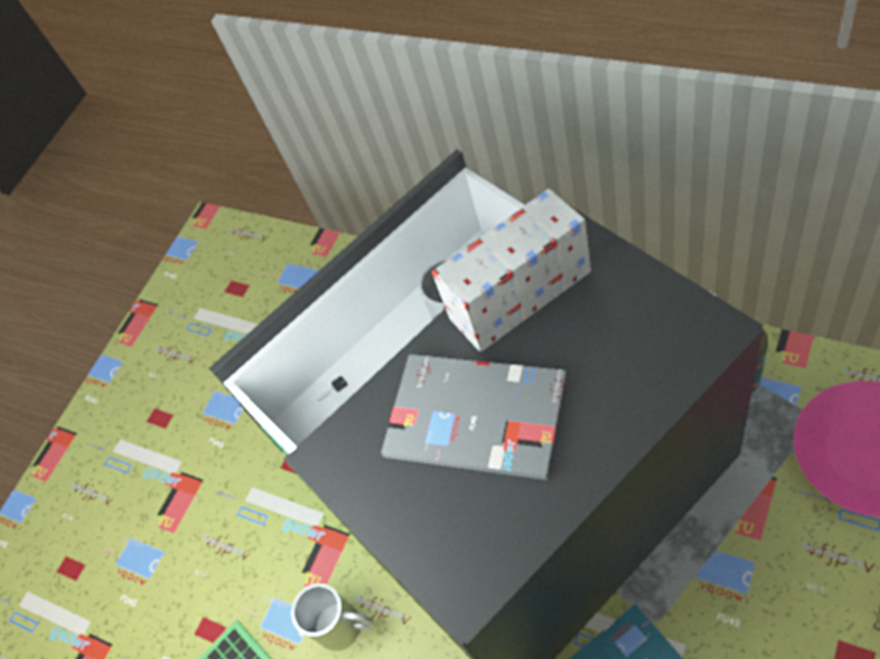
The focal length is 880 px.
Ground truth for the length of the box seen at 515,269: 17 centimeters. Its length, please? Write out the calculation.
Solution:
Physical size = 17.0 cm, as given
So the length is 17.0 cm.
